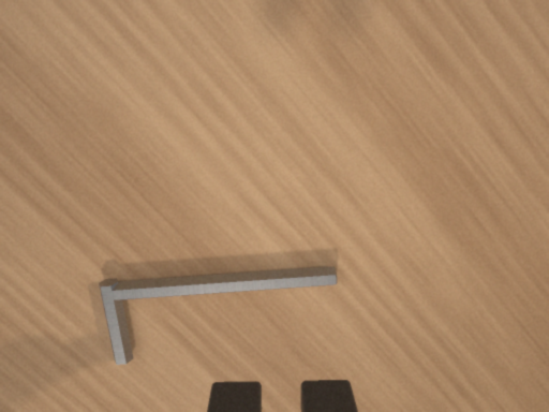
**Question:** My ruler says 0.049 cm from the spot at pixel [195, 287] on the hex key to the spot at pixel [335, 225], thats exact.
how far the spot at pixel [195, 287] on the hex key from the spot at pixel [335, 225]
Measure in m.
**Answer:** It looks closer to 0.049m, so I'd double-check that 0.049 cm.

